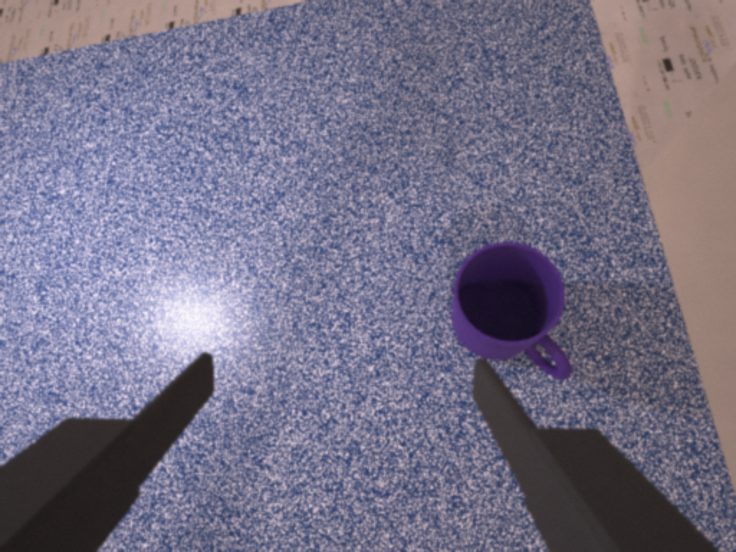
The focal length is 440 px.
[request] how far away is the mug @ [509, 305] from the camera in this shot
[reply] 42.5 cm or so.
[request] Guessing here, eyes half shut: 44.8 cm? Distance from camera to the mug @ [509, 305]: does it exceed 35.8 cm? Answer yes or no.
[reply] Yes.
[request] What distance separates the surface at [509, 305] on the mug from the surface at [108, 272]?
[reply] Roughly 45.6 cm in a straight line.
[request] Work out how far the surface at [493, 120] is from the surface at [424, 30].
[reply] About 15.8 cm.
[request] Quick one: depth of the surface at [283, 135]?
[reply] Somewhere near 53.3 cm.
